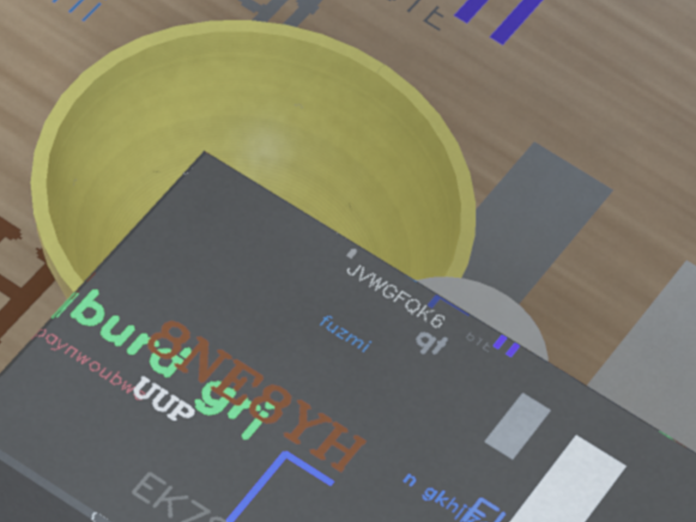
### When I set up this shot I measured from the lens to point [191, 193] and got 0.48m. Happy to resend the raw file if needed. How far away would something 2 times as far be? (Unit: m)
0.96m.

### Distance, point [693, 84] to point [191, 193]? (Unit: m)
0.303m.

